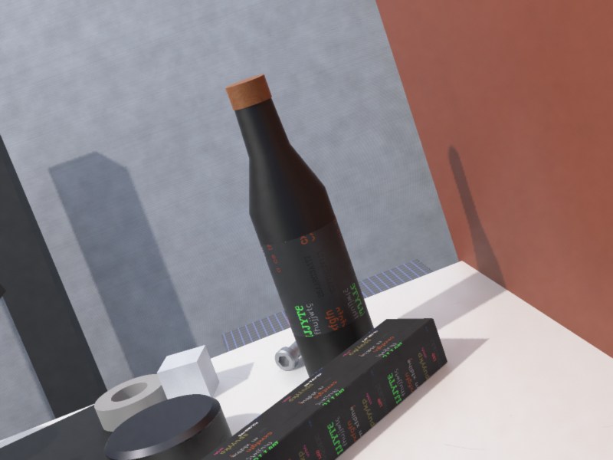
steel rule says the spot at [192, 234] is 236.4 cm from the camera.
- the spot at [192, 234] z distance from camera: 236.4 cm
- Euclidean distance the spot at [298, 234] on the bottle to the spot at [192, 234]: 181.4 cm
